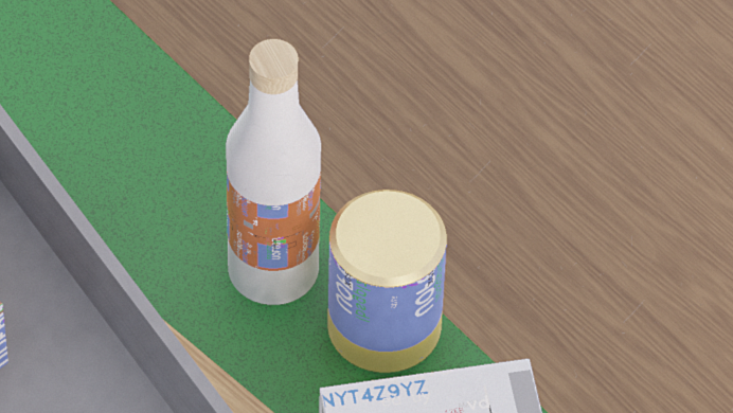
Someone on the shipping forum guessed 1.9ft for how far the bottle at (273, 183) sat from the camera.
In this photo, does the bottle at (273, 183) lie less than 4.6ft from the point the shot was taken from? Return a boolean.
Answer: False
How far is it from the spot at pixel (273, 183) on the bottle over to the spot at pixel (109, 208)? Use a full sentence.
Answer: The 3D distance between the spot at pixel (273, 183) on the bottle and the spot at pixel (109, 208) comes to 0.6ft.
